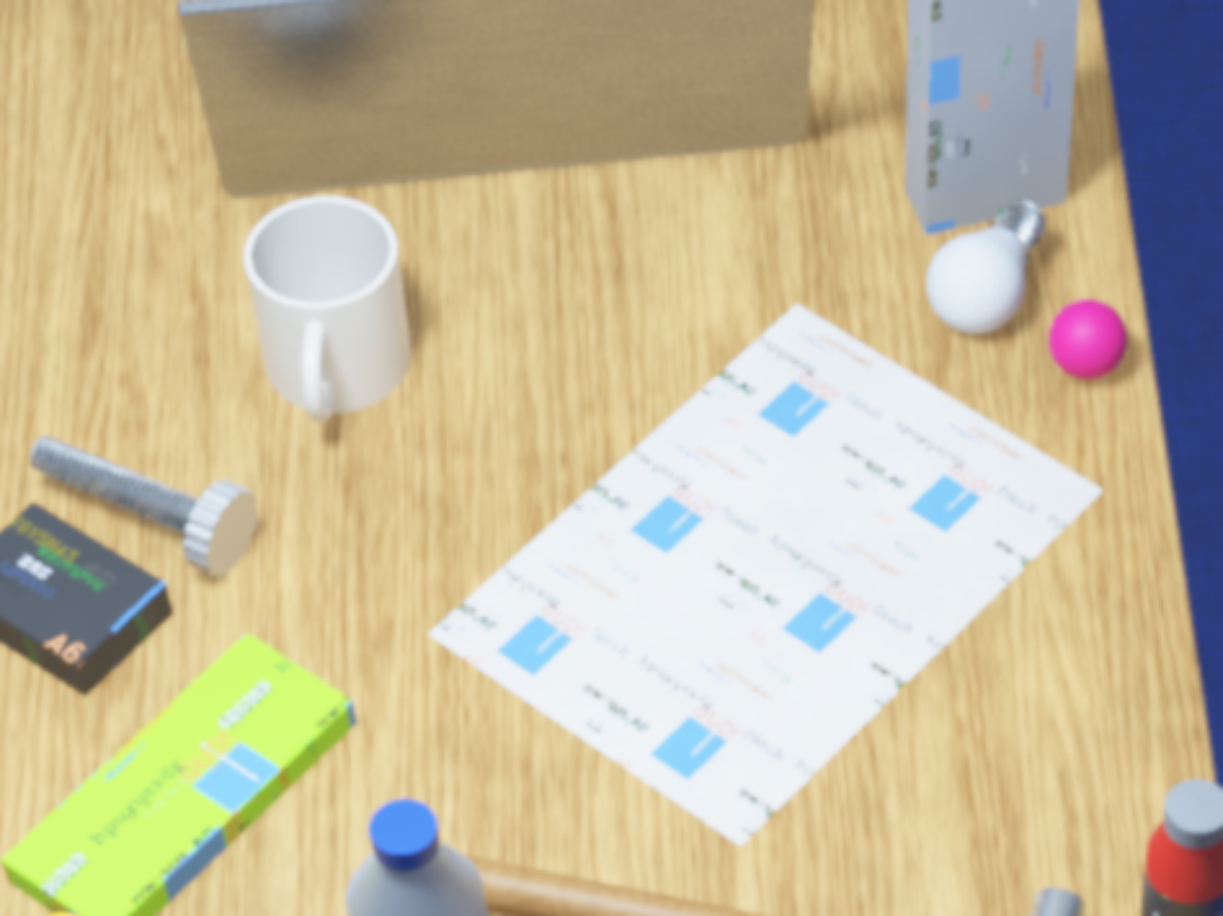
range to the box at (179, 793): 6.1 feet
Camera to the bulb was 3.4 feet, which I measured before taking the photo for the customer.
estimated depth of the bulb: 3.4 feet
